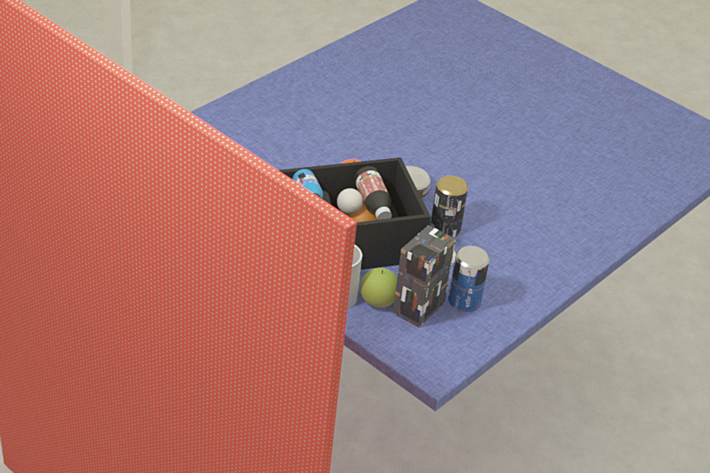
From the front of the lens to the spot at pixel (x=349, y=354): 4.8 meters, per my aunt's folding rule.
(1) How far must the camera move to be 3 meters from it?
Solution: It works out to 1.8 meters.
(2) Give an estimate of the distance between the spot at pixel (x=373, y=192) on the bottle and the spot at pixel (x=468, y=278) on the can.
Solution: Straight line: 0.38 meters.
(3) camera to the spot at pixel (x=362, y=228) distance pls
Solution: That's 3.47 meters.
